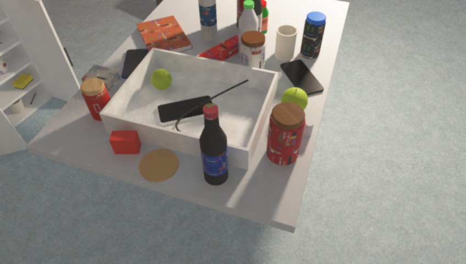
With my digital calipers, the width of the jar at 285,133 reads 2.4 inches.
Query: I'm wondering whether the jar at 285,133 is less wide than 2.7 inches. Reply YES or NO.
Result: YES
